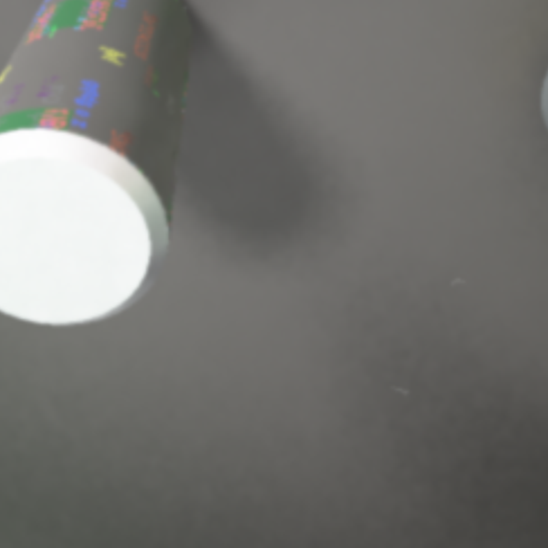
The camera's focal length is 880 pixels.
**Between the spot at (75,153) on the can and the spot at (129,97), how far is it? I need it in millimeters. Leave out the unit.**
32

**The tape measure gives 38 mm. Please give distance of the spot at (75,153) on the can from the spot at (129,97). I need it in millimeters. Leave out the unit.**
38

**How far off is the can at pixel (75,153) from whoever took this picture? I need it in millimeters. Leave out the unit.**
219

